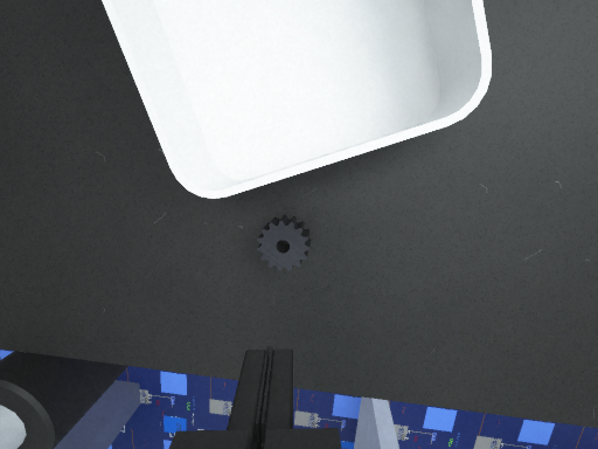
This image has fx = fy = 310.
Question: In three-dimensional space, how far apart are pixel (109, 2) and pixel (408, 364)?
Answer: 27.5 cm.

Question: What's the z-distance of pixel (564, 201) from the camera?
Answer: 18.8 cm.

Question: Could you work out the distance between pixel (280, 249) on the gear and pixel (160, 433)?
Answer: 162.6 cm.

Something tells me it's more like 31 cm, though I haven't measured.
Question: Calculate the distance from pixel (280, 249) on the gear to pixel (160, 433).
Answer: 162.6 cm.

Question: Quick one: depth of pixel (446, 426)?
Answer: 123.6 cm.

